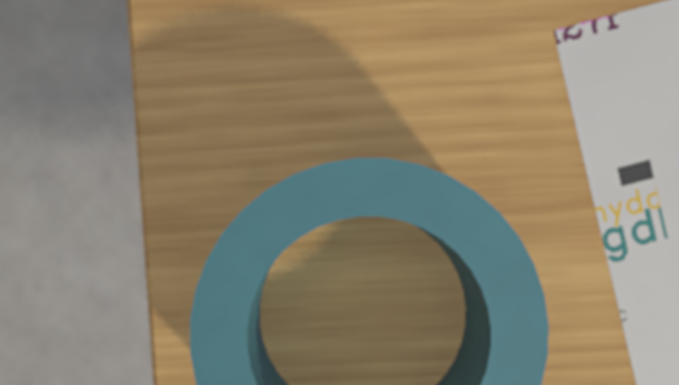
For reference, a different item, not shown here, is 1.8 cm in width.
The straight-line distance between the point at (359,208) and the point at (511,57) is 9.1 cm.
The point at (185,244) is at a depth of 30 cm.
